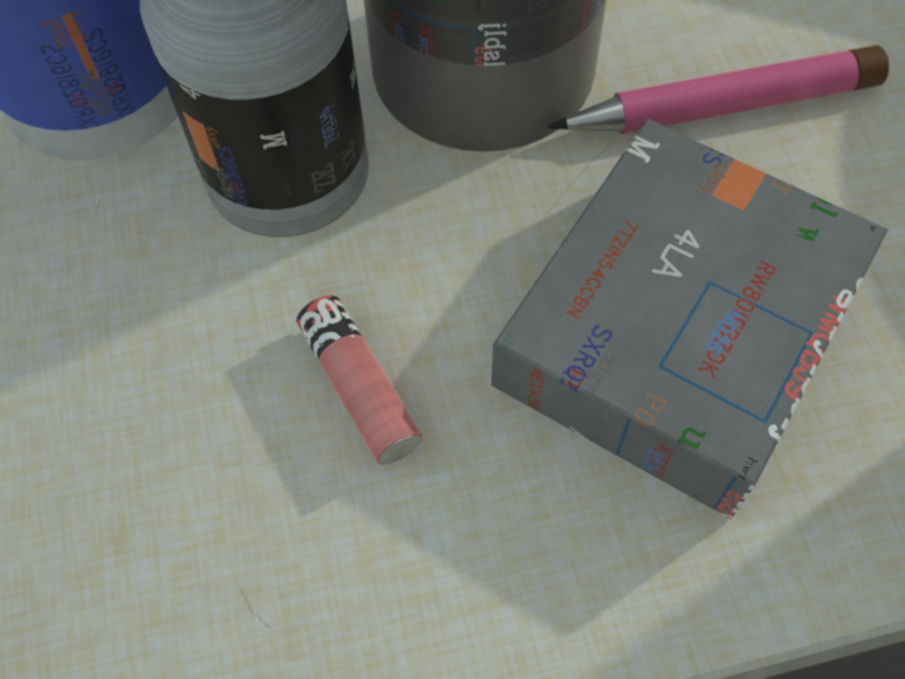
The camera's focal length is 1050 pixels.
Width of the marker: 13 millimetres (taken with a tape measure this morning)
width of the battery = 14 millimetres
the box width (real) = 75 millimetres
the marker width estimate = 13 millimetres
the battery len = 52 millimetres
